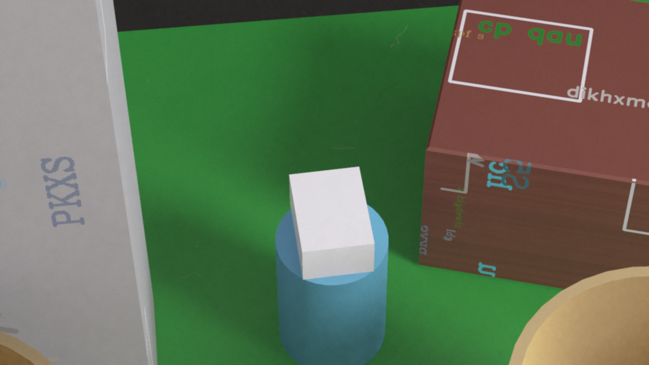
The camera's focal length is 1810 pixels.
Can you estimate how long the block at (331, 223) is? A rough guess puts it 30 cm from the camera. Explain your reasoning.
Depth ≈ 49.2 cm
Edge pixels: (323, 171), (340, 275)
Size in the image = √((340 - 323)² + (275 - 171)²) = 105 px
Actual size = depth × size in the image / focal length = 49.2 × 105 / 1810 = 2.9 cm
